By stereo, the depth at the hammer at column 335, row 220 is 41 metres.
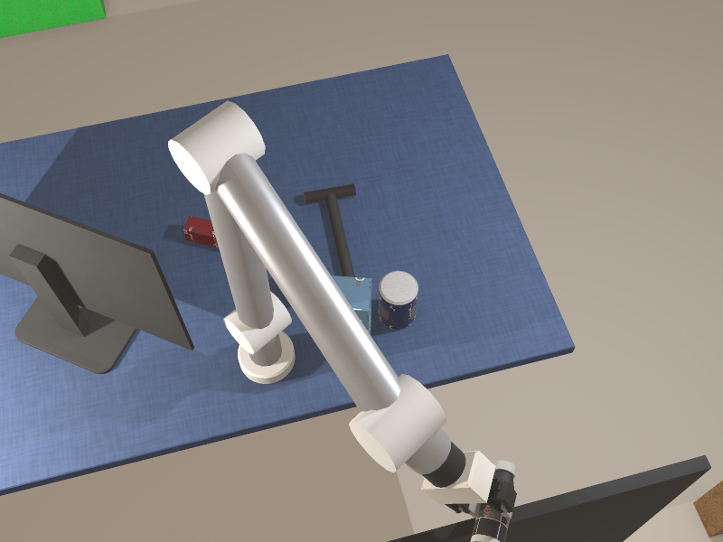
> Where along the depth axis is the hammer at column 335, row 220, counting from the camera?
About 1.72 metres, going by the photo. Is 41 metres a typo?
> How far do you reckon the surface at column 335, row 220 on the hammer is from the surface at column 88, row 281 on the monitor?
Looks like 0.53 metres.
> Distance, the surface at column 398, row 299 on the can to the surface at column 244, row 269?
Just about 0.39 metres.
